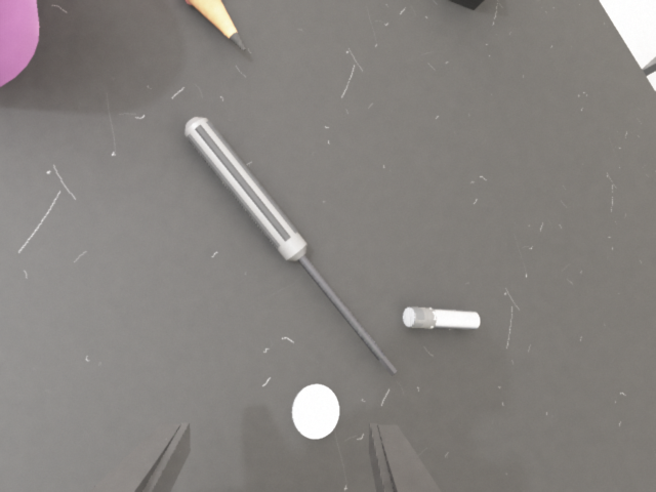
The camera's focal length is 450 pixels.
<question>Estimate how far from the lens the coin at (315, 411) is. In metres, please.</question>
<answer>The coin at (315, 411) has a depth from the camera of 0.195 metres.</answer>
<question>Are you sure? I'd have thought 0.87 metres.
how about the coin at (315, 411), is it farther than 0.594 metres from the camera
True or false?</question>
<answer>false</answer>
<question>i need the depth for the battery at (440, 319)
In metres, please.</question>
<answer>The battery at (440, 319) has a depth from the camera of 0.23 metres.</answer>
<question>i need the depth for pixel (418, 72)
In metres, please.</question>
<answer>Pixel (418, 72) is at a depth of 0.289 metres.</answer>
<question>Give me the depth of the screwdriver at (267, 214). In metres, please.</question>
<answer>The distance between the lens and the screwdriver at (267, 214) is 0.197 metres.</answer>
